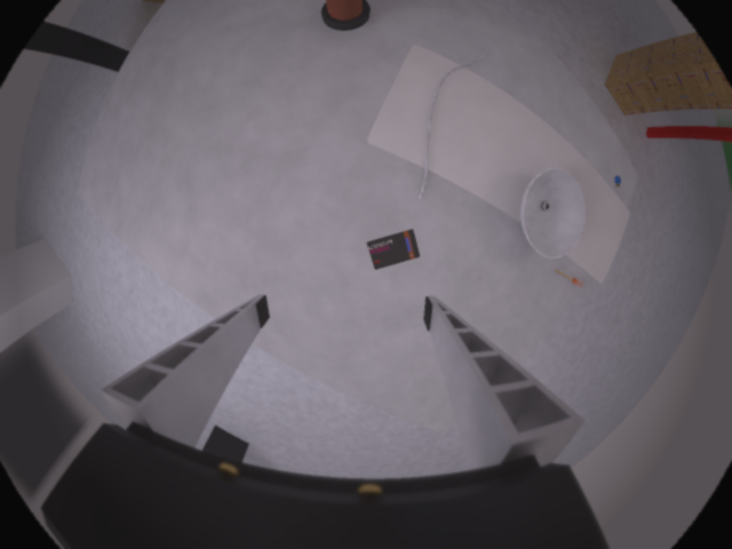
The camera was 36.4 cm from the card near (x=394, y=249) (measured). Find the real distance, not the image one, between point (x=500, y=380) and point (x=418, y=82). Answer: In the real scene, point (x=500, y=380) and point (x=418, y=82) are separated by 37.4 cm, point to point.
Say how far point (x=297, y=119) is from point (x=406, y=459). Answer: In the real scene, point (x=297, y=119) and point (x=406, y=459) are separated by 185.5 cm, point to point.
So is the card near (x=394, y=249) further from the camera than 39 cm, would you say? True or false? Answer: False
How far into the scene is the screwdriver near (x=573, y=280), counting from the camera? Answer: Relative to the camera, the screwdriver near (x=573, y=280) sits at a depth of 37.5 cm.
